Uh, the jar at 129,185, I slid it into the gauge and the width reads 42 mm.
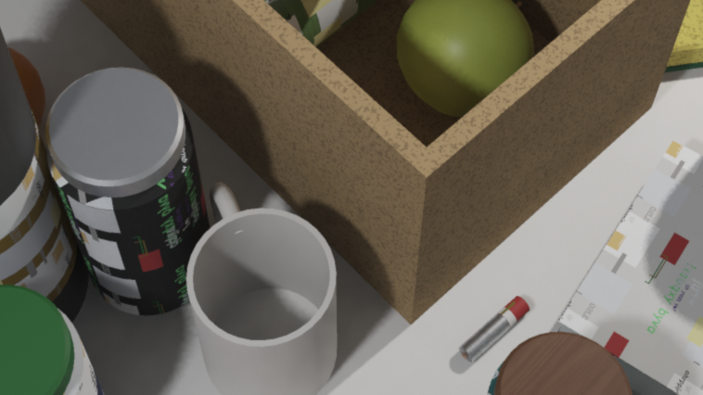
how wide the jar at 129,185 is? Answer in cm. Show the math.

Physical size: about 4.2 cm (given)
No estimate is needed, so the answer is 4.2 cm.
